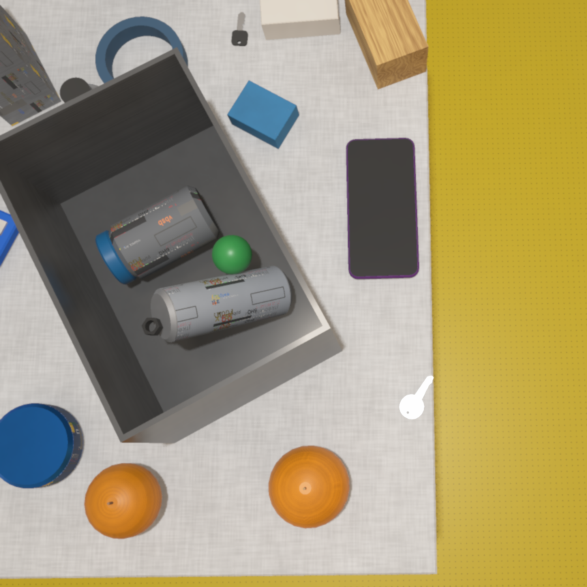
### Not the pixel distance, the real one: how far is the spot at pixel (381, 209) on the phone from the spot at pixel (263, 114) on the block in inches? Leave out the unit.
6.5

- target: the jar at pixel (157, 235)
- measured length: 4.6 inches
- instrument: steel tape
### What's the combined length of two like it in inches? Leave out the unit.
9.2

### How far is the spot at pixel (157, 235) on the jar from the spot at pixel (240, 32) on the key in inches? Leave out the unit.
10.7

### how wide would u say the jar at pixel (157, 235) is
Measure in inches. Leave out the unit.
2.4

